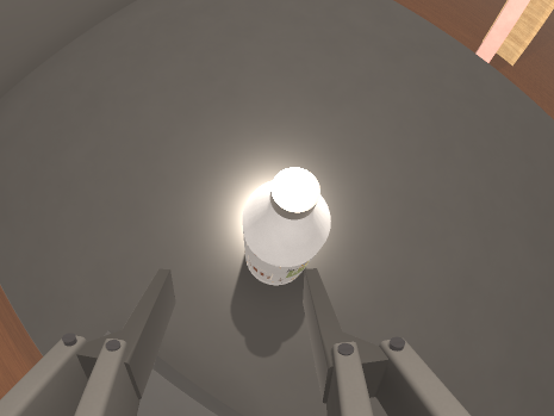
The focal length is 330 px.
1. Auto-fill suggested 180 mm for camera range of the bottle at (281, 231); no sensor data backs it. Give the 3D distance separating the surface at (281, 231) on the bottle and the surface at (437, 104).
~394 mm
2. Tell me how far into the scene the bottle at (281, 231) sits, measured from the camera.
Looks like 218 mm.
